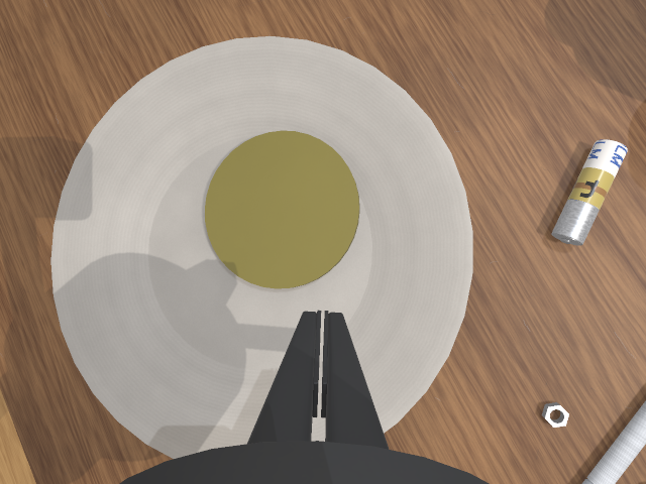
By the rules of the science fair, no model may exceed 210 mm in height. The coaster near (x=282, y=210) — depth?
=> 235 mm.
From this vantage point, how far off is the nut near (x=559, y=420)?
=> 209 mm.
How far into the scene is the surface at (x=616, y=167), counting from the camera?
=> 205 mm.
